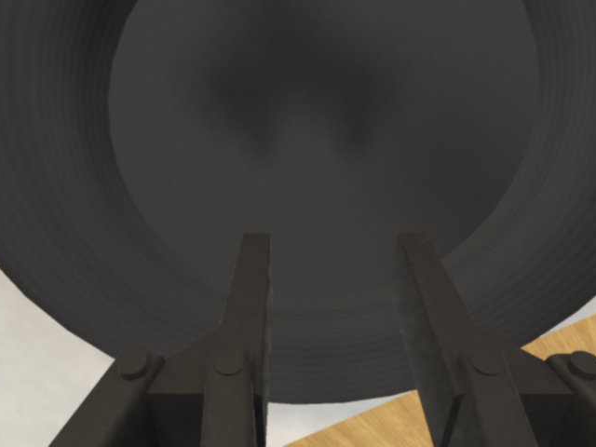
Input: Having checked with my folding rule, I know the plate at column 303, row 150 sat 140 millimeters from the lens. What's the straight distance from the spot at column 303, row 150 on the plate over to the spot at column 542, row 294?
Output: It comes to 97 millimeters.
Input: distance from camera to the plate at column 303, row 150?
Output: The answer is 140 millimeters.
